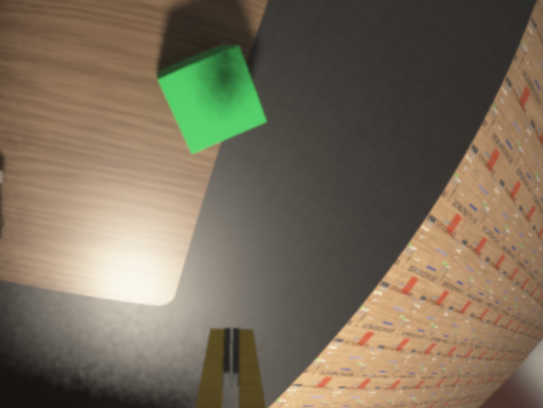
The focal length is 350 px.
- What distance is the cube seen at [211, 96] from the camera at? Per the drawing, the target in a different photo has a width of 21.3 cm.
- 14.3 cm.
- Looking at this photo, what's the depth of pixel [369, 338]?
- 140.6 cm.
